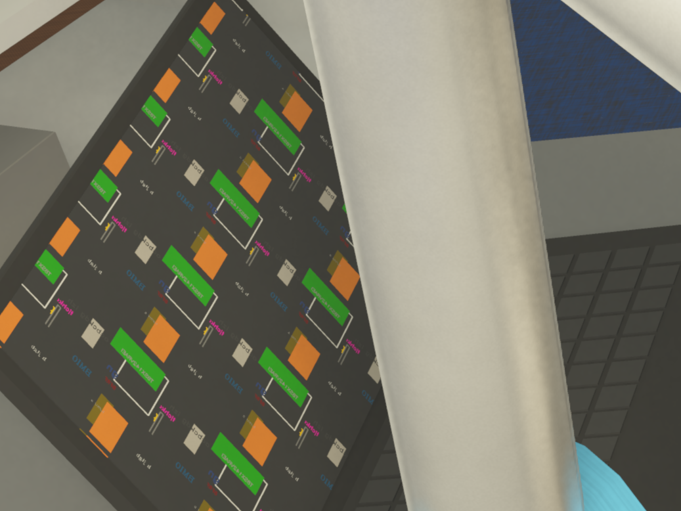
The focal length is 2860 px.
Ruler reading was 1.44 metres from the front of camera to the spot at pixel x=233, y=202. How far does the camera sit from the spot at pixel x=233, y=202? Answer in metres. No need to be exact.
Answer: 1.44 metres
